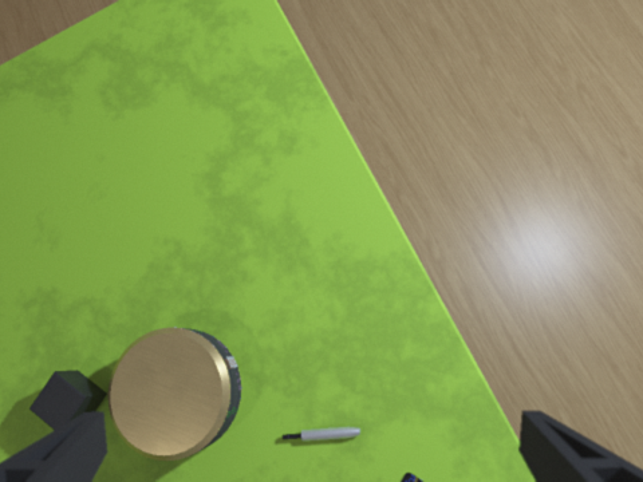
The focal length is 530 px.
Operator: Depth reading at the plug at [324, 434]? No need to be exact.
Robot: Estimated at 35 cm.
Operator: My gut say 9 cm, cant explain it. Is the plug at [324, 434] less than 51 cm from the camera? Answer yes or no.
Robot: yes
